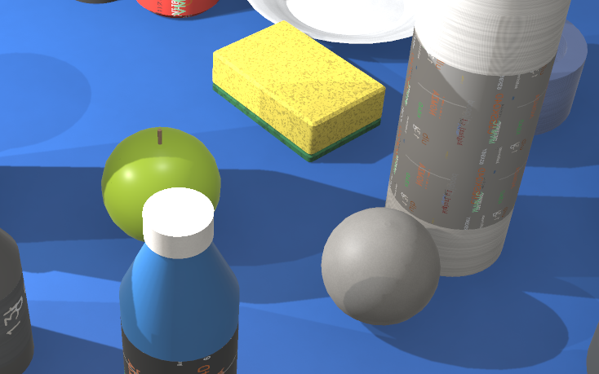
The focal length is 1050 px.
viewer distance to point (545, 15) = 20.8 inches
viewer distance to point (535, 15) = 20.7 inches
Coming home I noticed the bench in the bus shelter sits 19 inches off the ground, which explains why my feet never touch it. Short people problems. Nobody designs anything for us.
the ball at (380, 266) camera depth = 22.4 inches
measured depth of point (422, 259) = 22.7 inches
